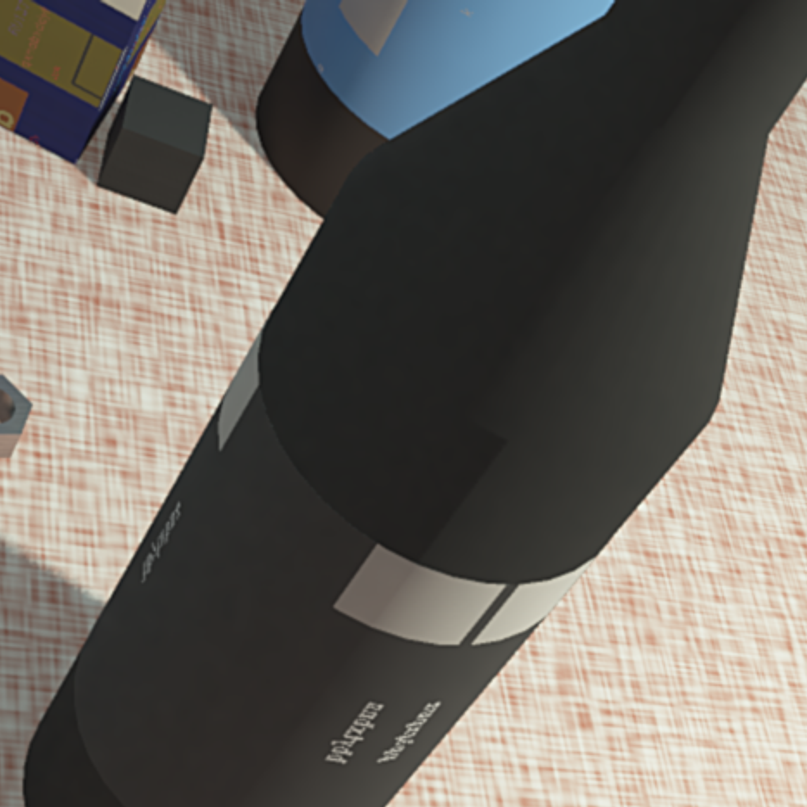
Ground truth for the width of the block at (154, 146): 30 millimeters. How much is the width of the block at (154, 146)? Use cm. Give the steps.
True size = 3.0 cm (given)
There's nothing to calculate: the width is 3.0 cm.
